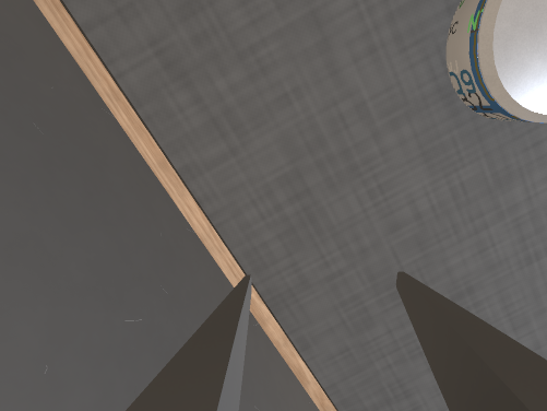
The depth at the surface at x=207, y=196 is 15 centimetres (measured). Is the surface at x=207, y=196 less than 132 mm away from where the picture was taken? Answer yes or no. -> No
